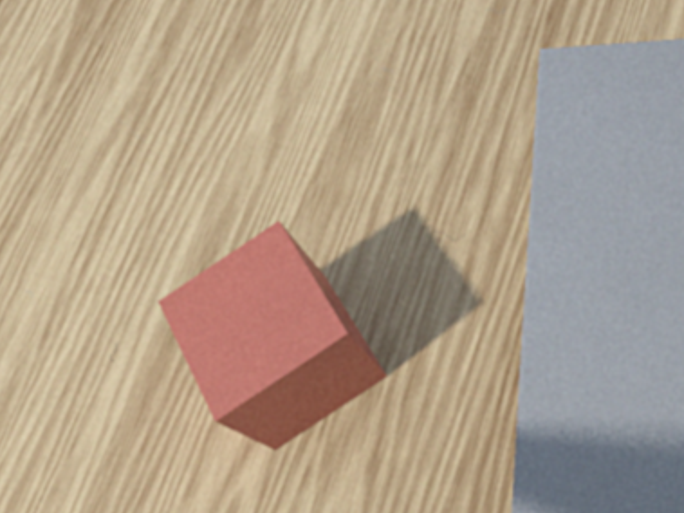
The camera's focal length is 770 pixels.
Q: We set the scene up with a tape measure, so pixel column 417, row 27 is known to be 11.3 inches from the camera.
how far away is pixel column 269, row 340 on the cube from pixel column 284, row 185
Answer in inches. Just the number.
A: 3.4
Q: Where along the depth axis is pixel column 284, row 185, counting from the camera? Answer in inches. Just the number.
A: 10.9
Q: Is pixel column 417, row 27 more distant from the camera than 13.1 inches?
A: no
